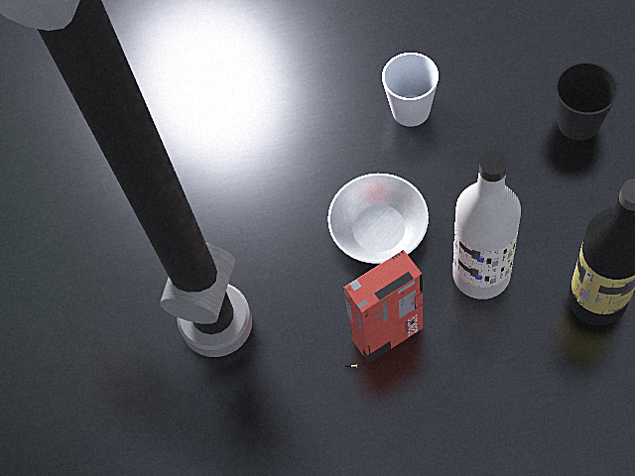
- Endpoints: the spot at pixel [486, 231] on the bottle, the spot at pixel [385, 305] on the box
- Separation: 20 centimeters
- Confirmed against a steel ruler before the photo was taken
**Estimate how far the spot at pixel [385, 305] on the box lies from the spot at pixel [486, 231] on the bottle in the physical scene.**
Straight line: 20 centimeters.

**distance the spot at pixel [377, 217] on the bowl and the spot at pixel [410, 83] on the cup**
Straight line: 28 centimeters.

